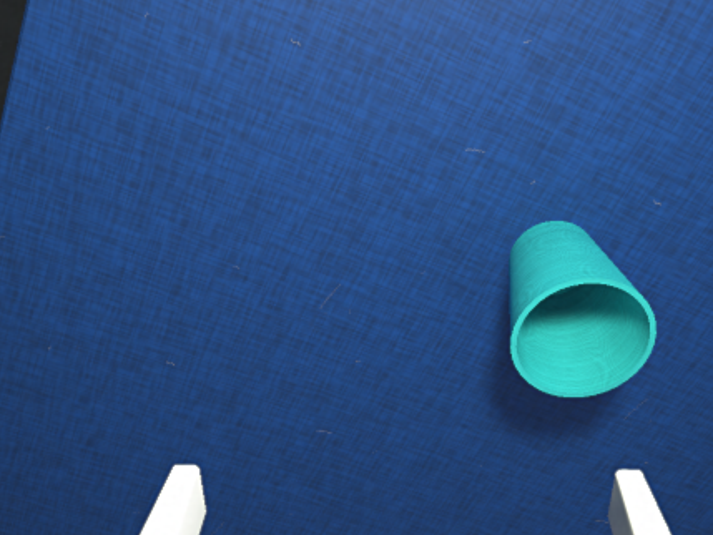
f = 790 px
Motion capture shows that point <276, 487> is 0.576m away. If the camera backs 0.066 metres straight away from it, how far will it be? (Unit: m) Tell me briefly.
Going by the figure you gave, it's 0.642 metres.
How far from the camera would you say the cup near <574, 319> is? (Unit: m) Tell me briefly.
It's 0.463 metres away.
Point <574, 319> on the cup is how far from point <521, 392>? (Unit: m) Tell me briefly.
It comes to 0.086 metres.
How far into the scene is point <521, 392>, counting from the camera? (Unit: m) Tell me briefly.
That's 0.529 metres.
